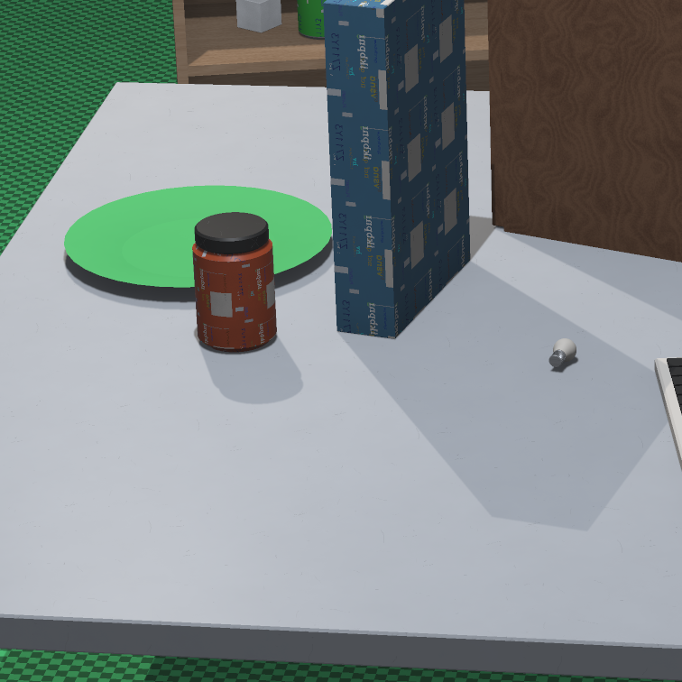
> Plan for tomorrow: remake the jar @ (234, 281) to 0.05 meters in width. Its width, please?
The jar @ (234, 281): about 0.07 meters.
